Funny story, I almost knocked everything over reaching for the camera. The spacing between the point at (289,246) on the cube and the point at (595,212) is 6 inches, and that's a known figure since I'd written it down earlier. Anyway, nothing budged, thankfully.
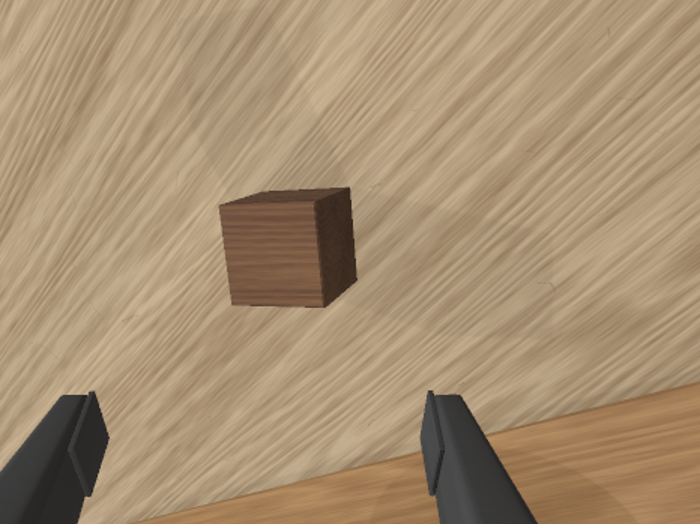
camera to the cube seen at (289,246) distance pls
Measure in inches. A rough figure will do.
12 inches

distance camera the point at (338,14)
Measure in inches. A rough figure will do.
13 inches

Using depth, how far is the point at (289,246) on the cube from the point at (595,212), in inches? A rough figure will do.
6 inches

